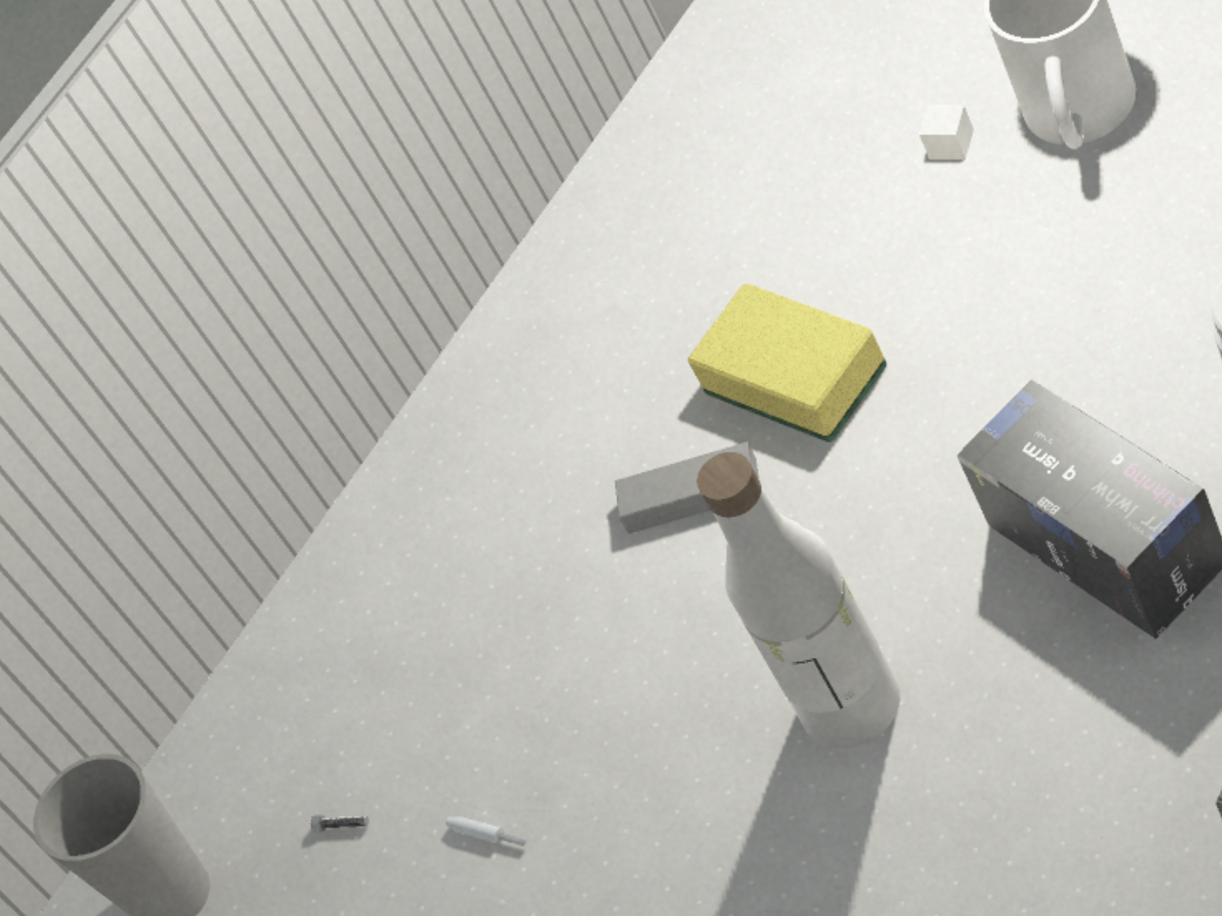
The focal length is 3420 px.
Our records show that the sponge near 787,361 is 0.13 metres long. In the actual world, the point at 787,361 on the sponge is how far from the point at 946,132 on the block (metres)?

I get 0.24 metres.

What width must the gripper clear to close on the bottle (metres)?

0.07 metres wide.

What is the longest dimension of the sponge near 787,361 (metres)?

0.13 metres, going by the figure you gave.

